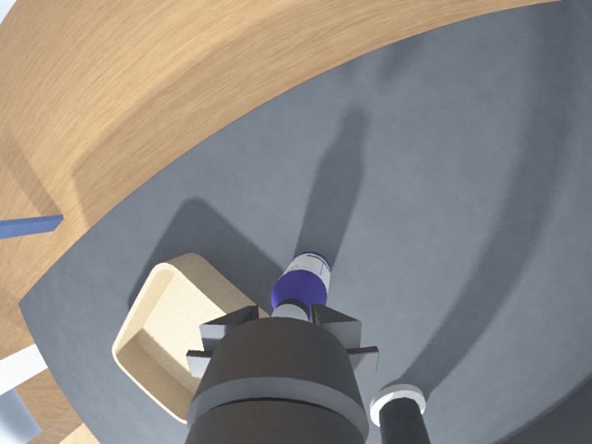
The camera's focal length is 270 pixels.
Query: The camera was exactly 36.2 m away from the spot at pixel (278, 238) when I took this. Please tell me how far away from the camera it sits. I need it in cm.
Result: 36.2 m can't be right. It looks like about 36.2 centimeters.
